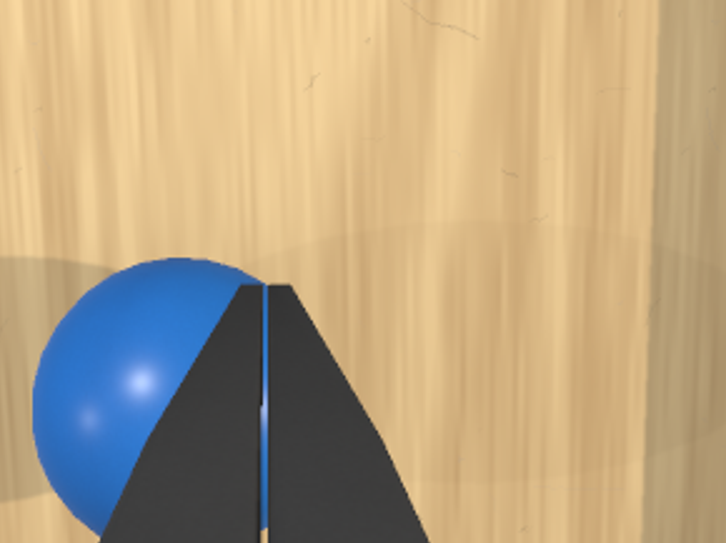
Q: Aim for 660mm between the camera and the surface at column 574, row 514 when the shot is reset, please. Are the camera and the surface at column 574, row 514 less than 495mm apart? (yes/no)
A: yes
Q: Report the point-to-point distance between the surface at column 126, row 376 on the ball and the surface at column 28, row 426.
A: 80mm
